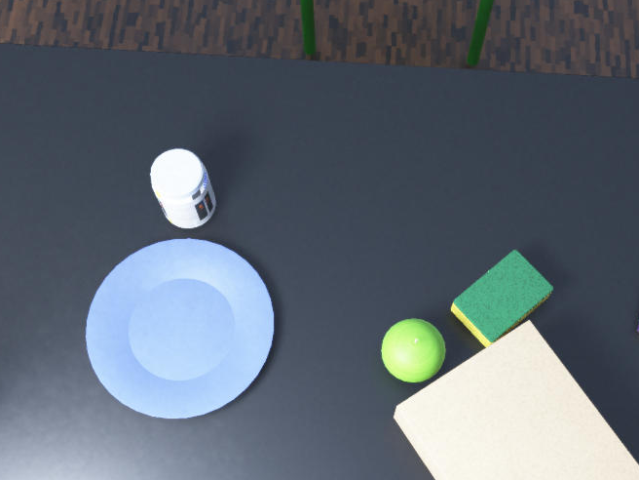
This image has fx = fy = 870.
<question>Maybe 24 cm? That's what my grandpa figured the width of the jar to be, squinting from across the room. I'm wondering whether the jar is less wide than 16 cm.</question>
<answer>yes</answer>
